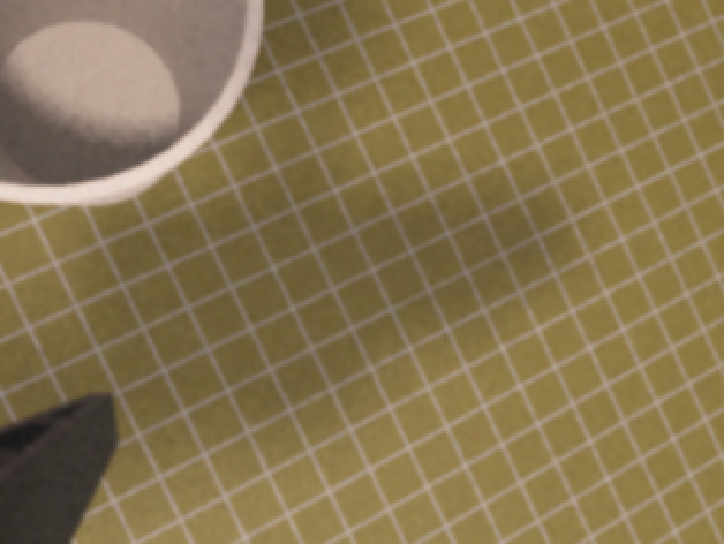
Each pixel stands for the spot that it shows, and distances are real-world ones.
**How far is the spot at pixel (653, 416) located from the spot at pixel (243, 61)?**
19.9 cm

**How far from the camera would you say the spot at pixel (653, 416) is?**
32.9 cm

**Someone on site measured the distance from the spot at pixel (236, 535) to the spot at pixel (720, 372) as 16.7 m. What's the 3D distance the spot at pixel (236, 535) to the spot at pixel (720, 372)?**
I think there's been a mix-up: it looks like 16.7 cm, not 16.7 m.

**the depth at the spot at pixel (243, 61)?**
20 cm

